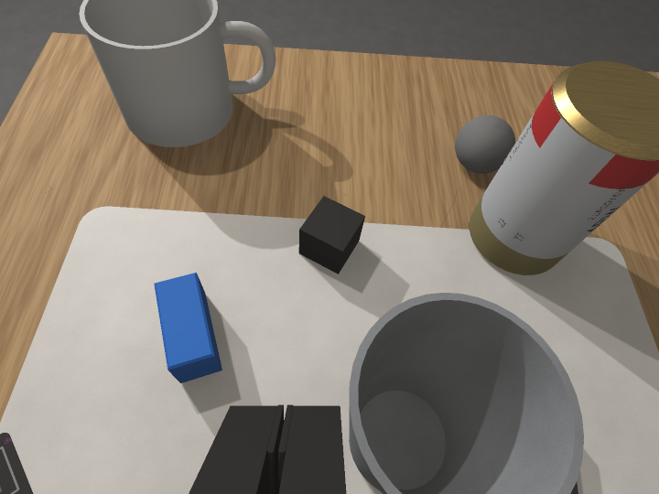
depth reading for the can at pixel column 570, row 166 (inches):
8
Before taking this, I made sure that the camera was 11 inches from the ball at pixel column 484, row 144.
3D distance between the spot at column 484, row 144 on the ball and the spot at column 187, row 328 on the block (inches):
8
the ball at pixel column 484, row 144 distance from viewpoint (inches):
11
